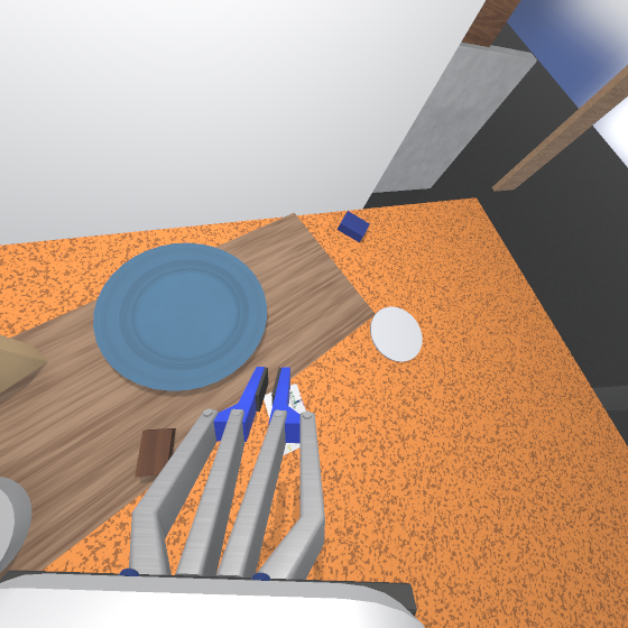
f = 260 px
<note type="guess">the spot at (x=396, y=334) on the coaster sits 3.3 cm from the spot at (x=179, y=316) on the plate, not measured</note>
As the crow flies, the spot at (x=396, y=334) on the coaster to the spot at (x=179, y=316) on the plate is 36.4 cm.
